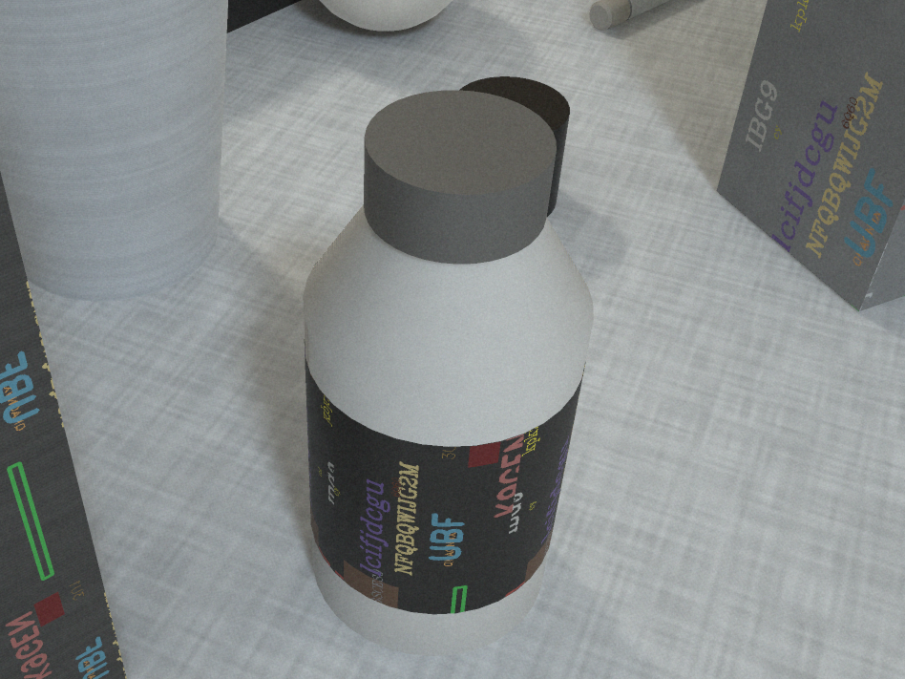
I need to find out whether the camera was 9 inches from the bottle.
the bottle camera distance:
7.1 inches.
